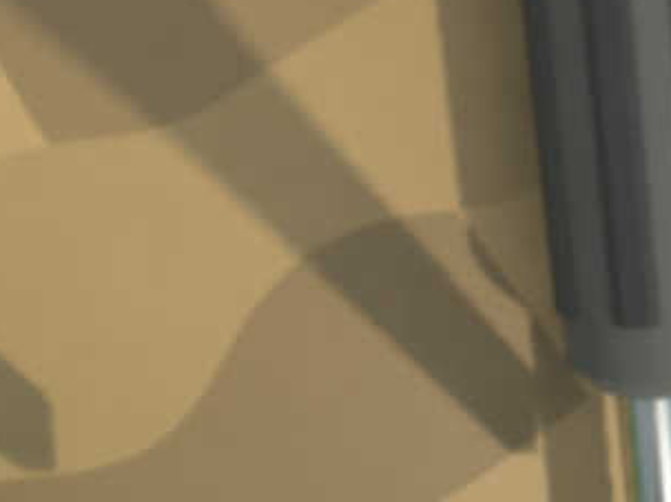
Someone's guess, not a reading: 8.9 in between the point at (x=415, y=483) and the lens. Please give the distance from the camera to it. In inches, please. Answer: 4.9 in
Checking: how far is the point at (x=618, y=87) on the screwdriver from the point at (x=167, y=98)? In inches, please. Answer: 2.1 in
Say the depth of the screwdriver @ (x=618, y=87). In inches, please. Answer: 3.7 in
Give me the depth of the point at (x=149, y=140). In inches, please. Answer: 4.4 in
